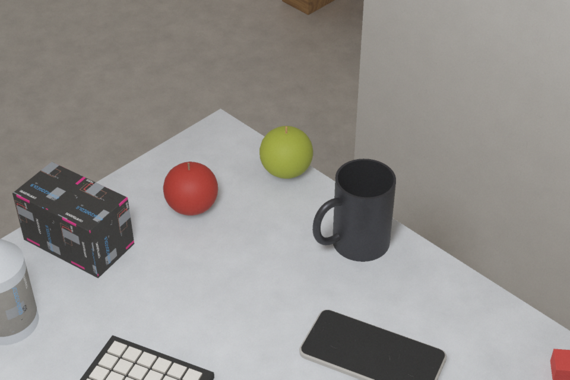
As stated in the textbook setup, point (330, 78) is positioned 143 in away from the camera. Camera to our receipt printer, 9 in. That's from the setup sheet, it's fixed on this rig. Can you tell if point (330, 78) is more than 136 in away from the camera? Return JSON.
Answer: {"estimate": true}
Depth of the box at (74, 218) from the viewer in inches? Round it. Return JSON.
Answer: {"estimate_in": 55}
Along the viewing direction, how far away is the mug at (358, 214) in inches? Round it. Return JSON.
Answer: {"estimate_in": 55}
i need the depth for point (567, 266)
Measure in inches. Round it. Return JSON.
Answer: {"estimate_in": 74}
